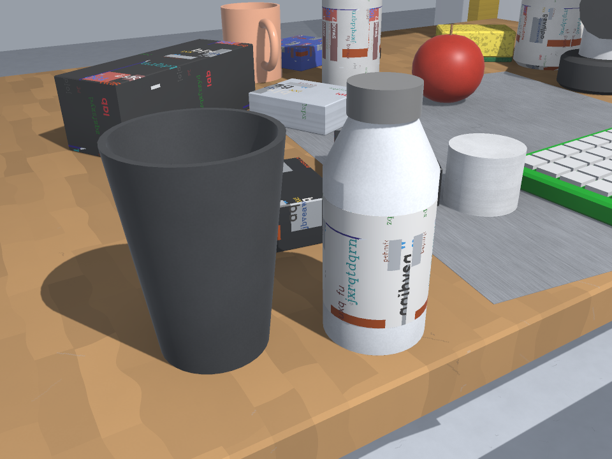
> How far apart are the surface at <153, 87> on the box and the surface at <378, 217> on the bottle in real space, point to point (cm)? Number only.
31.8
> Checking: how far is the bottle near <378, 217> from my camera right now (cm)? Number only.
22.9
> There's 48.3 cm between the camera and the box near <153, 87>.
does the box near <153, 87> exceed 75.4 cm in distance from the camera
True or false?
false
